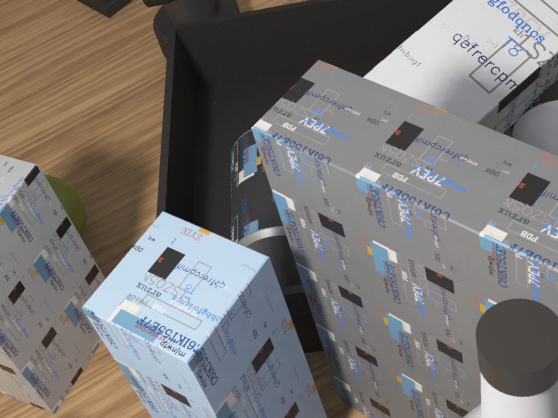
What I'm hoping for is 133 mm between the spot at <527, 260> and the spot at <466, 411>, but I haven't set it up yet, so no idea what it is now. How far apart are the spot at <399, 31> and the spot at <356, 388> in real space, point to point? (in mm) 355 mm
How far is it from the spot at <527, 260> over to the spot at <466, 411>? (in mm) 177 mm
